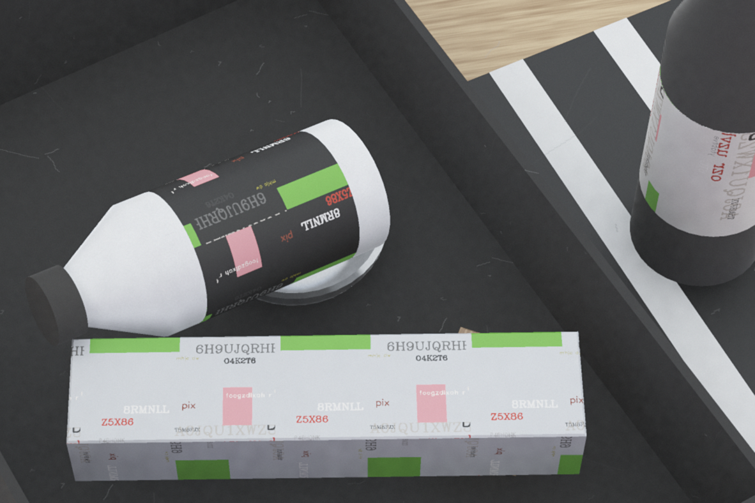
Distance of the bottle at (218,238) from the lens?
~0.923m

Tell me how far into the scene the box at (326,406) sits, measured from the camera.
~0.907m

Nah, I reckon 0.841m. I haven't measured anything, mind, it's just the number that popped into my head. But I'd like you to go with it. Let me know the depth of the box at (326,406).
~0.907m

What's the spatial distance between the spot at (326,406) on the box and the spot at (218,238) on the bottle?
~0.081m

